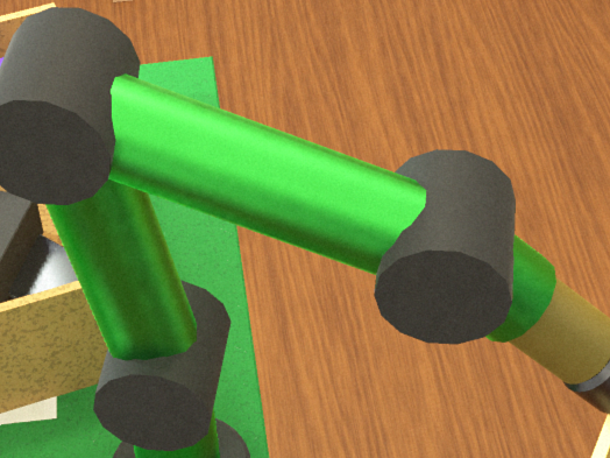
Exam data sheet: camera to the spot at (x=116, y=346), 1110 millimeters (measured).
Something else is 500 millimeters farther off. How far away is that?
1610 millimeters
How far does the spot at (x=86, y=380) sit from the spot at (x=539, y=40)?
2000 millimeters
